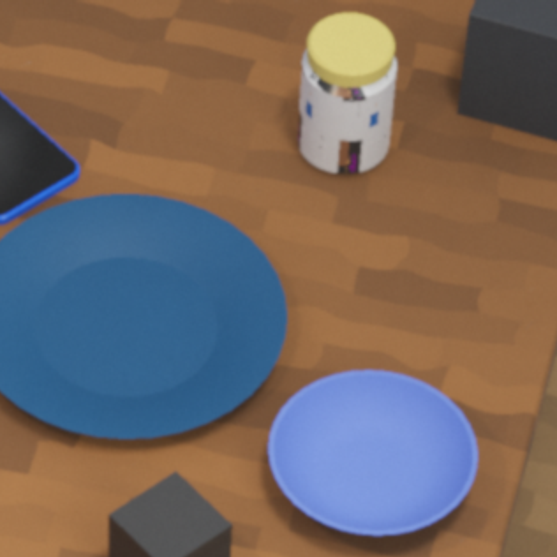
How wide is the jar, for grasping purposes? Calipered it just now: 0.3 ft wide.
0.3 ft
